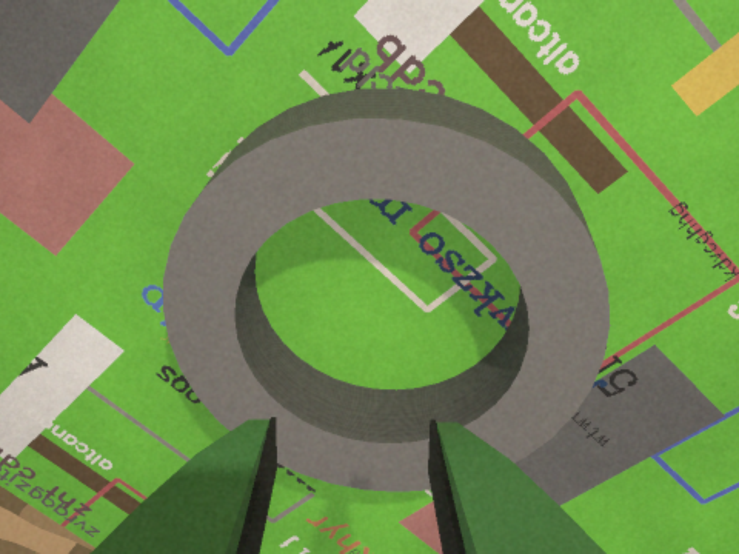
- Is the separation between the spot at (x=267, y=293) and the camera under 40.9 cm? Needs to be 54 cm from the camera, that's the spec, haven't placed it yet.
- yes
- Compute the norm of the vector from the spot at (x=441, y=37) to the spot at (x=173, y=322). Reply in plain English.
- The distance from the spot at (x=441, y=37) to the spot at (x=173, y=322) is 10 cm.
